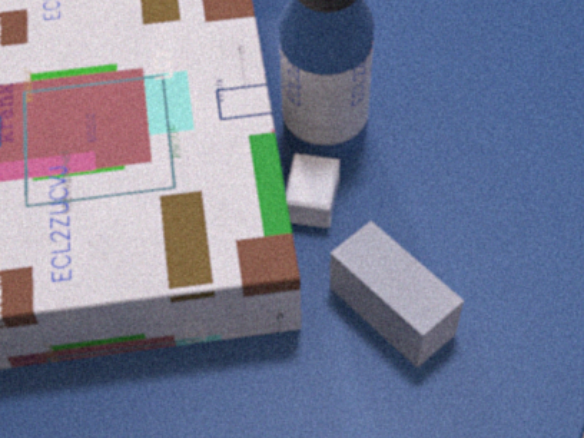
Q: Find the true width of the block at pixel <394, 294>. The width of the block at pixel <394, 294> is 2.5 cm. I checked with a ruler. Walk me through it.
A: Real size = 2.5 cm (as stated)
So the width is 2.5 cm.
